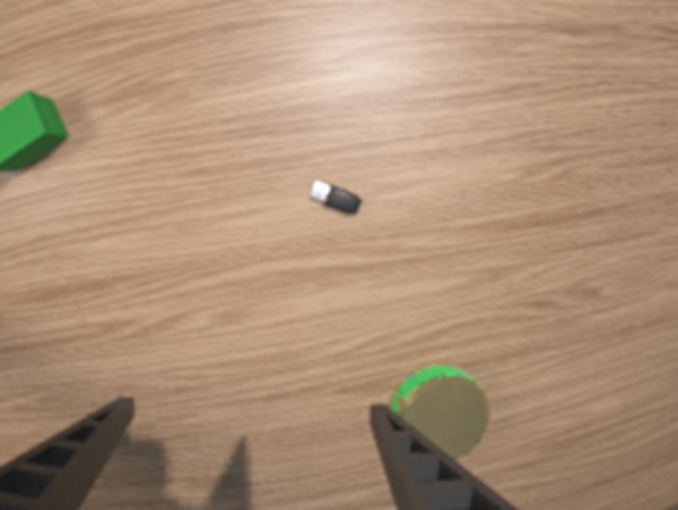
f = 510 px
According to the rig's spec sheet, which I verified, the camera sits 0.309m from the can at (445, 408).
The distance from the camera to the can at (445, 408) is 0.309m.
